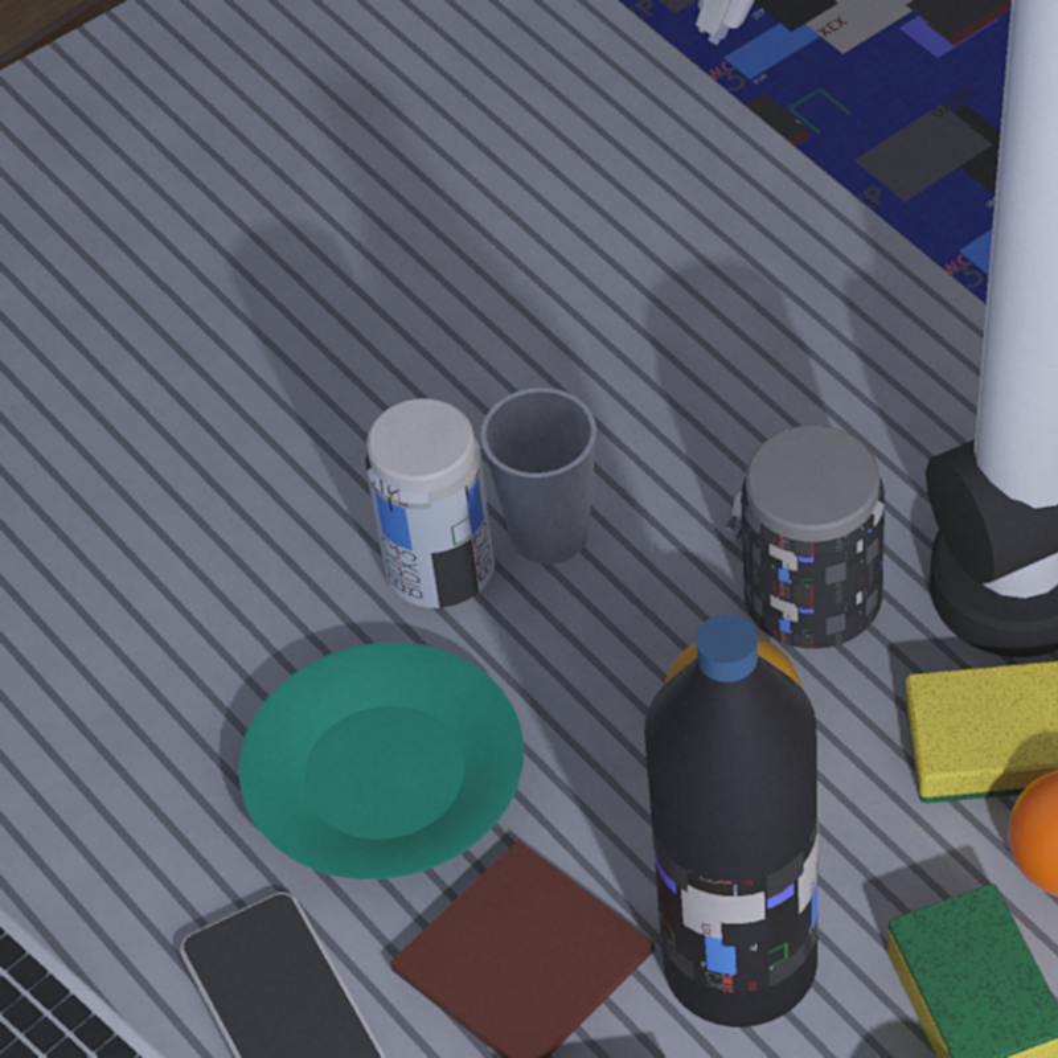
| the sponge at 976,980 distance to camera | 1.81 m |
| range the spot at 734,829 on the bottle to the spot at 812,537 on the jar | 0.28 m |
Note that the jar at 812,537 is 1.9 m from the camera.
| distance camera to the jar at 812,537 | 1.9 m |
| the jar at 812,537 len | 0.14 m |
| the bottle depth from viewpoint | 1.67 m |
